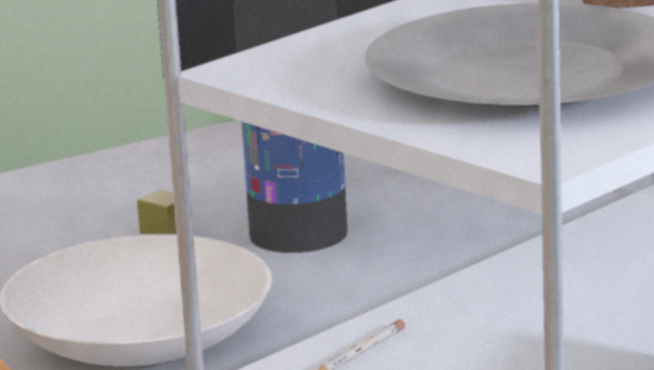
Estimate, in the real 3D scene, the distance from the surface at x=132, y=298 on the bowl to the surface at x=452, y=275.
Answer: approximately 0.23 m
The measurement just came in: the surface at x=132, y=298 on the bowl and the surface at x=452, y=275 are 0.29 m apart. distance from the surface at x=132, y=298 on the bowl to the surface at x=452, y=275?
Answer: 0.29 m
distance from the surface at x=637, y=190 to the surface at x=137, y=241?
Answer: approximately 0.52 m
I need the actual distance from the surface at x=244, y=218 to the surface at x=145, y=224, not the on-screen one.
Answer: approximately 0.1 m
